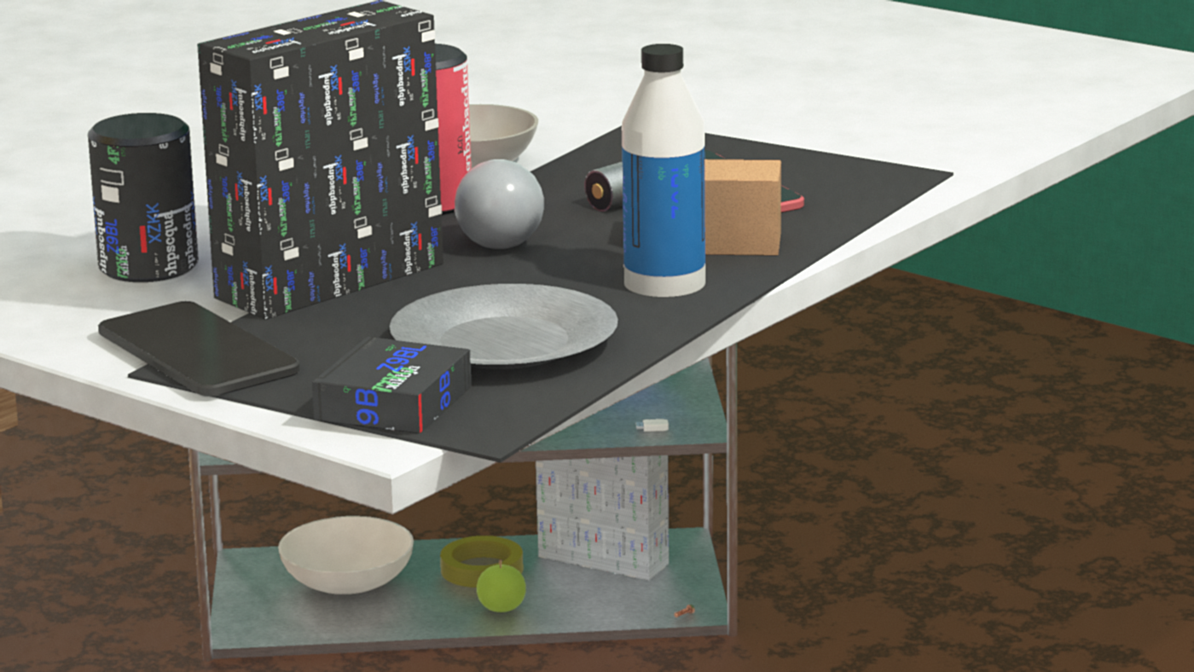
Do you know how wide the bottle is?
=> 0.06 metres
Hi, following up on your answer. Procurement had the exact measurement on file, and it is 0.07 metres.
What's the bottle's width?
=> 0.07 metres
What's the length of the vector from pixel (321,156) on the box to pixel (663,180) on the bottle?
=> 0.3 metres
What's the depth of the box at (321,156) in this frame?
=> 2.66 metres
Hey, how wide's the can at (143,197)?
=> 0.09 metres
